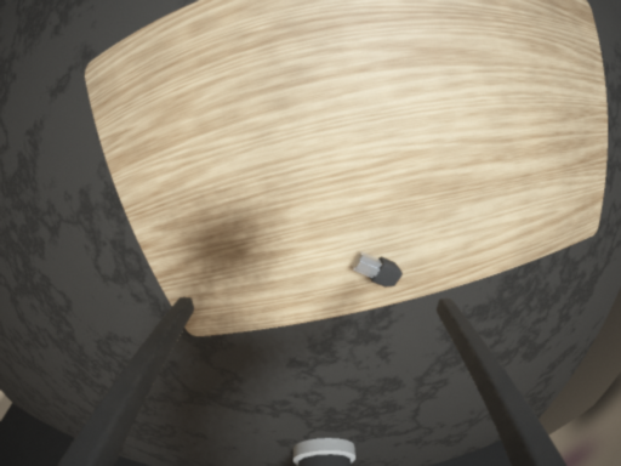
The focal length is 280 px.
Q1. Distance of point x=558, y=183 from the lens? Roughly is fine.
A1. 6 inches.

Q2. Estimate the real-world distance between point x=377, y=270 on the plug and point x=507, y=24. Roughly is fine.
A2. 8 inches.

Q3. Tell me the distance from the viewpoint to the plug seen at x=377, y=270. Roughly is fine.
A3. 7 inches.

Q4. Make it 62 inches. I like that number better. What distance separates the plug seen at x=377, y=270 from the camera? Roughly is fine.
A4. 7 inches.

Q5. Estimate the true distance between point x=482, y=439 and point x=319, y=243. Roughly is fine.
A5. 22 inches.

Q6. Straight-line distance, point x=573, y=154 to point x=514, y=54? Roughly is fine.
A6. 4 inches.

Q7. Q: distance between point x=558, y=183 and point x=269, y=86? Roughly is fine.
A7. 9 inches.

